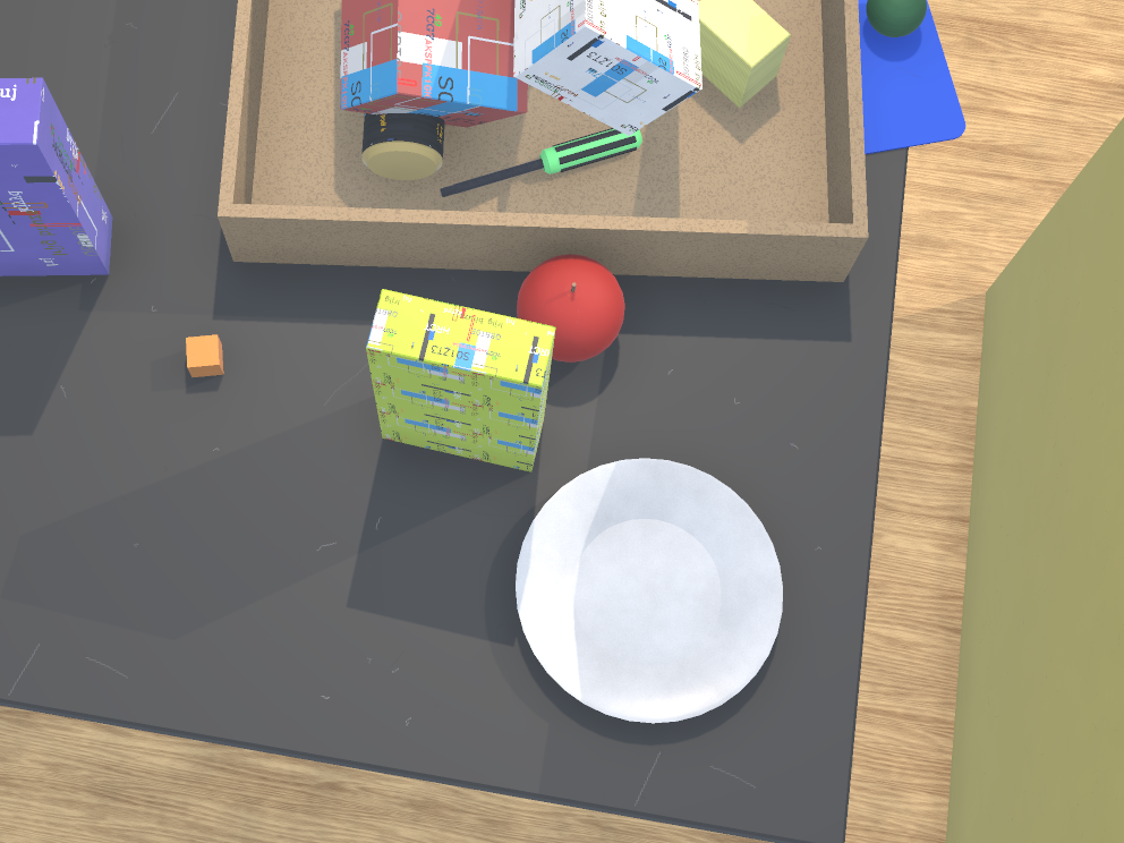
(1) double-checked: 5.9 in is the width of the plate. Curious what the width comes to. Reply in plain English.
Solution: According to the information above, 5.9 in.
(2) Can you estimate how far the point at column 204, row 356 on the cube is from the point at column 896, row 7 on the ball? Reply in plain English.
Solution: Straight line: 18.8 in.
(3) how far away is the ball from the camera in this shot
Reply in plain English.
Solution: Depth: 41.8 in.
